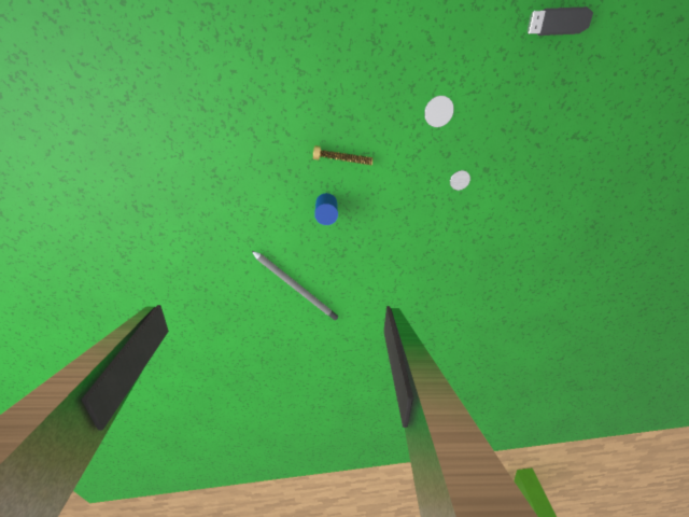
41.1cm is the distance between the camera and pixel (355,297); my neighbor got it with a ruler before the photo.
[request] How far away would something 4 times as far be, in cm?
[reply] 164.4
